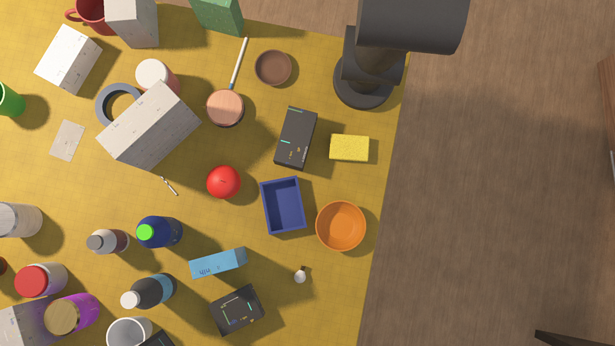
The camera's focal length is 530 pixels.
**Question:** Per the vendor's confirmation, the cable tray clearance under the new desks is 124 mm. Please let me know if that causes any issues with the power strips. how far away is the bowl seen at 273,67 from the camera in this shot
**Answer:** 1220 mm

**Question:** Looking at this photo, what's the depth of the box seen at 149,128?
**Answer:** 995 mm

